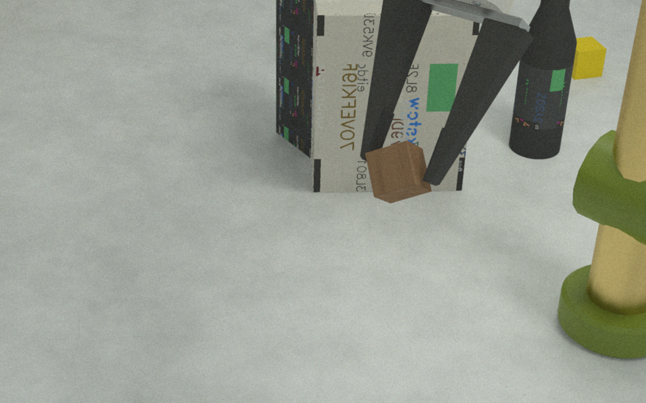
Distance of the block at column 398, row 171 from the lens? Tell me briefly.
26.1 inches or so.

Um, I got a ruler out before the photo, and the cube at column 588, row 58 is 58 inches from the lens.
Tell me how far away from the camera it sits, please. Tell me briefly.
I'll go with the given 58 inches.

